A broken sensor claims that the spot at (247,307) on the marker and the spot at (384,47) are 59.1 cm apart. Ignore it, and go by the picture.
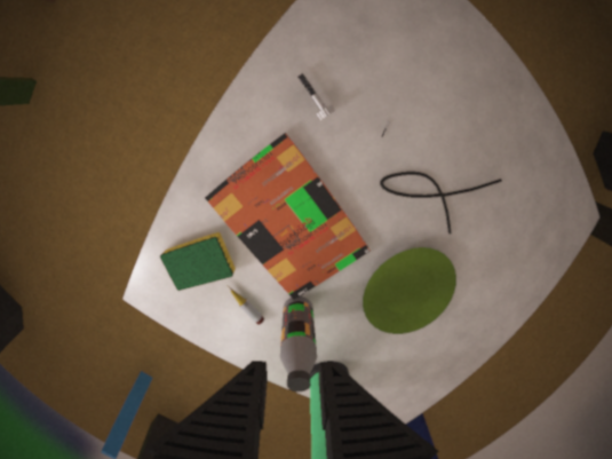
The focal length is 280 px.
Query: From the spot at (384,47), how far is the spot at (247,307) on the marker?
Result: About 44.9 cm.
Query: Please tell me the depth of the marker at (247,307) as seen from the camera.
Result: About 43.7 cm.
